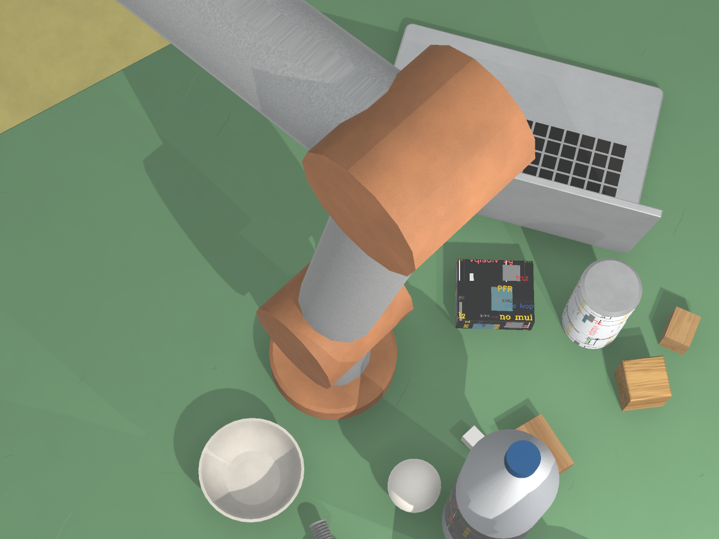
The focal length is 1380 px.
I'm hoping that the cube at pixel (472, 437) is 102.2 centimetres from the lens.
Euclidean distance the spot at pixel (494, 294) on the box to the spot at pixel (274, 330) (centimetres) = 29.2
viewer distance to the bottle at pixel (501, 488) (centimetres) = 122.2
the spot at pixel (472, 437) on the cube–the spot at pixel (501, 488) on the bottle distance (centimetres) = 27.4
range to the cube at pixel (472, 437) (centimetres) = 149.6
